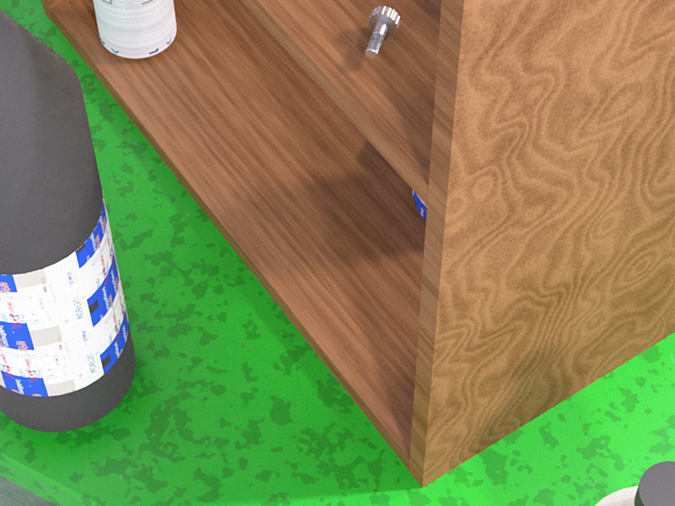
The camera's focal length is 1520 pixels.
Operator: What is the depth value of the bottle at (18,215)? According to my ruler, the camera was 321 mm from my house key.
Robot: About 724 mm
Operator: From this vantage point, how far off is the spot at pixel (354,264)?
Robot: About 939 mm
